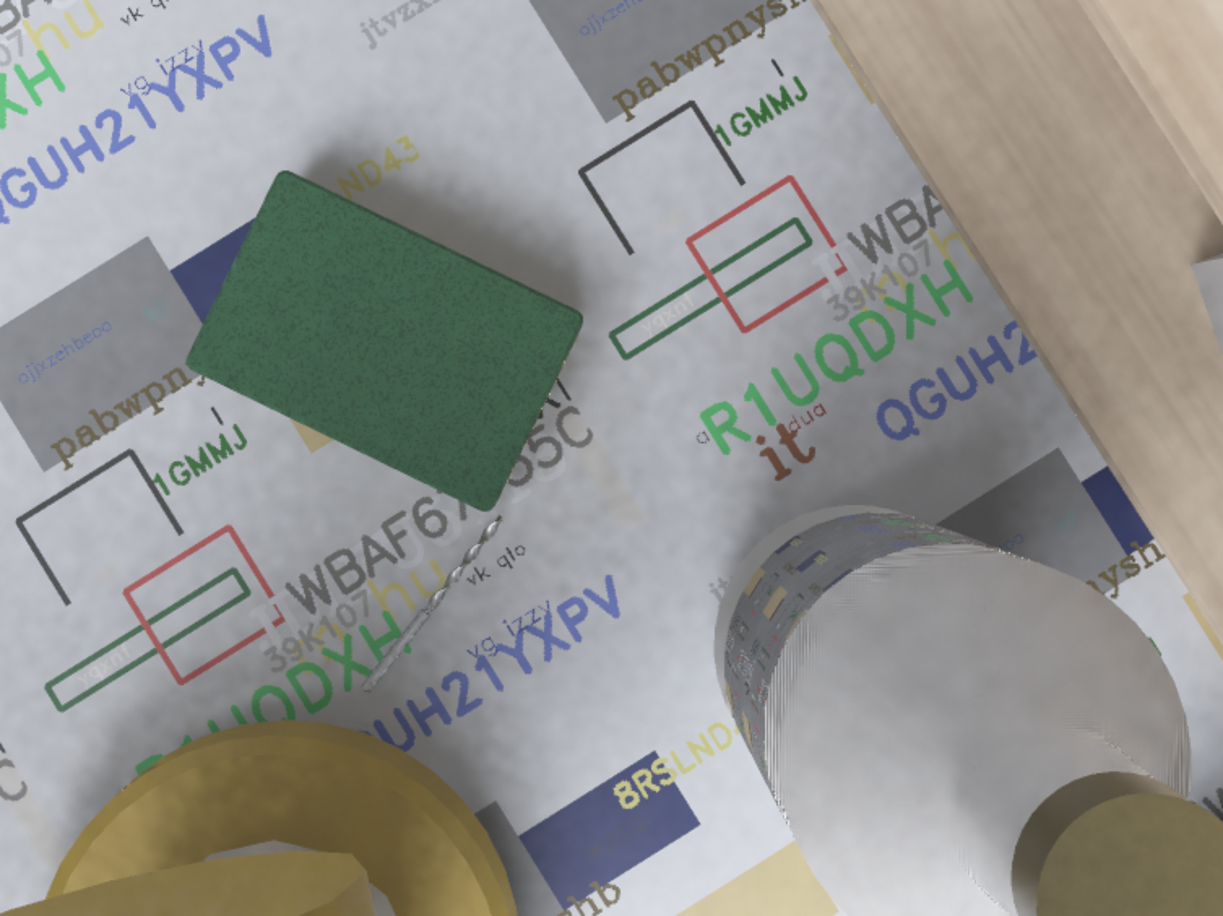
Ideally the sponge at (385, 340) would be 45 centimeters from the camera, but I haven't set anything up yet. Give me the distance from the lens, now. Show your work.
Physical span ≈ 8.7 cm
Edge pixels: (232, 266), (538, 415)
Apparent span = √((538 − 232)² + (415 − 266)²) = 340 px
Focal length ≈ 2240 px
Distance = focal length × physical span / apparent span = 2240 × 8.7 / 340 = 57.3 cm
